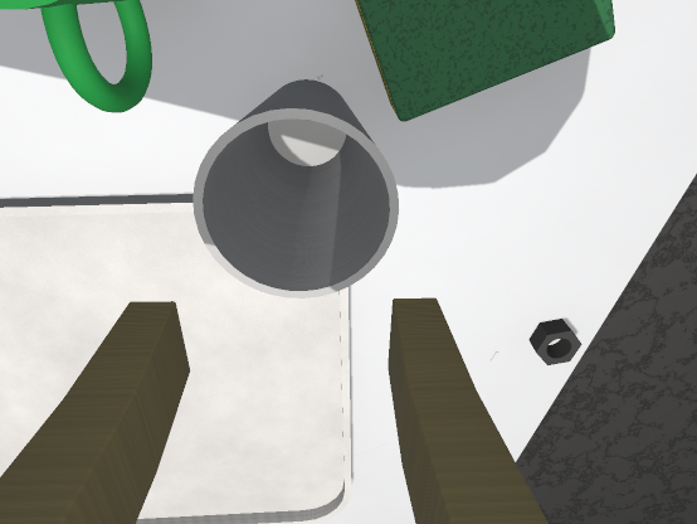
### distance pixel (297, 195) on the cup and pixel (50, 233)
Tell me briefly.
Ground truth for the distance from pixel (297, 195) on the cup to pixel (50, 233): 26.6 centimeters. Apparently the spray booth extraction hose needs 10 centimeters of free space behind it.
Using the given value, 26.6 centimeters.

